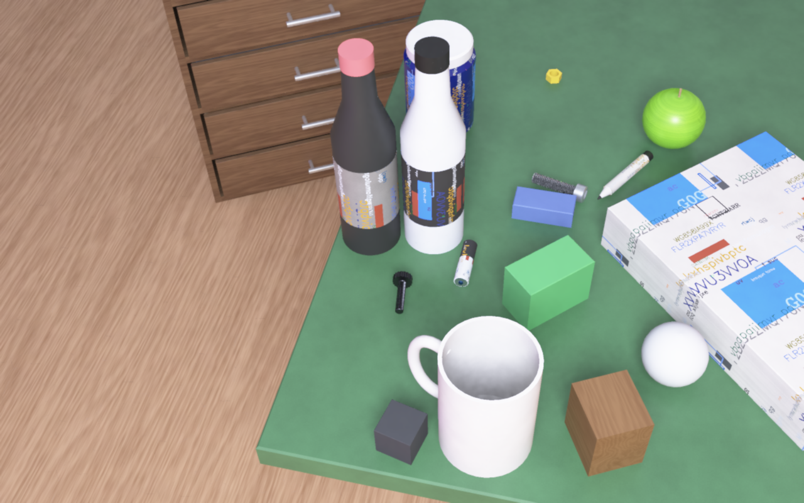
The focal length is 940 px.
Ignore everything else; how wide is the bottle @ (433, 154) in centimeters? 5.8
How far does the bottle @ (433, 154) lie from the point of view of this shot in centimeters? 84.4
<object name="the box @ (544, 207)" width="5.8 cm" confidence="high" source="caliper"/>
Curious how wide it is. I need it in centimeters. 5.8
